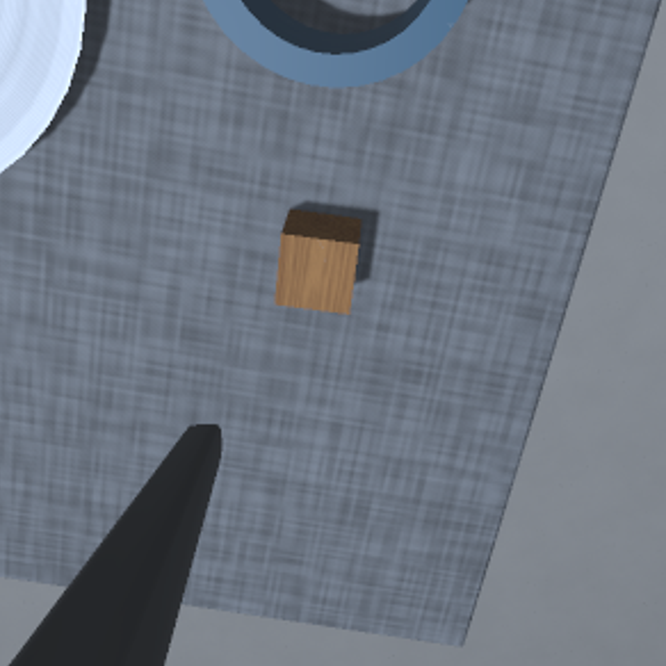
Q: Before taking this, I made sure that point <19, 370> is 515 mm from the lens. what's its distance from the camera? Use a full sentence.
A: The camera is separated from point <19, 370> by 515 mm.
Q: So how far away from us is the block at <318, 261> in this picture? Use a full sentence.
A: The depth of the block at <318, 261> is 437 mm.
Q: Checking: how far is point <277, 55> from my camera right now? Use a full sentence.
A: Relative to the camera, point <277, 55> sits at a depth of 379 mm.
